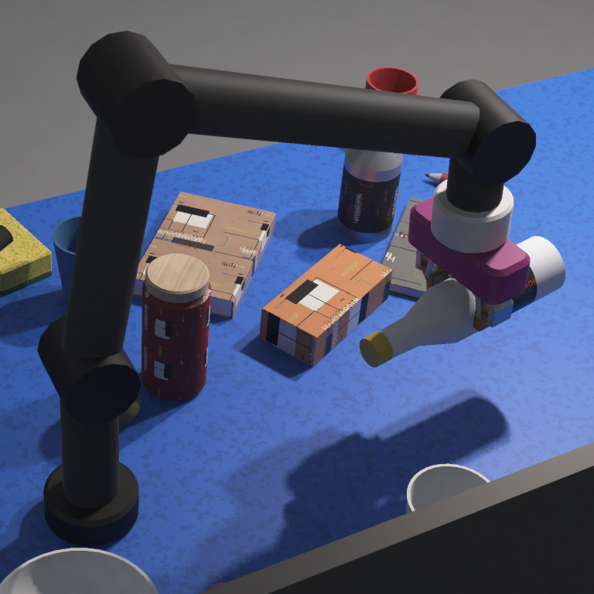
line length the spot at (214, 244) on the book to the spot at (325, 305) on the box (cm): 17
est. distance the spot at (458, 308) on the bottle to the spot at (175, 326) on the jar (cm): 28
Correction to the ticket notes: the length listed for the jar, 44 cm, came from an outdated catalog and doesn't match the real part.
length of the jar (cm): 16
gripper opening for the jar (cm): 7
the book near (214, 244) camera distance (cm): 157
